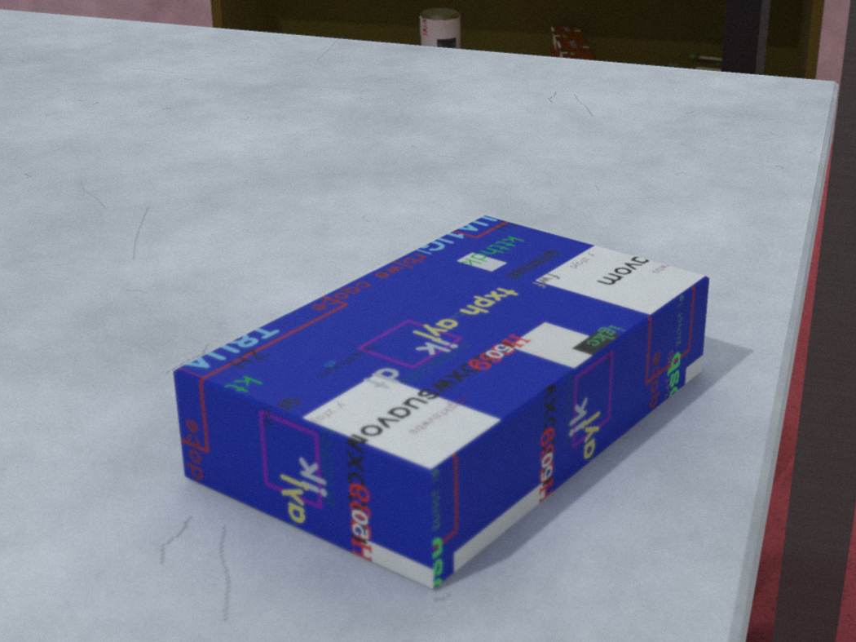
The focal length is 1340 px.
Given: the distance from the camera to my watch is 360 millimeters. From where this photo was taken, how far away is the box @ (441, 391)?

285 millimeters

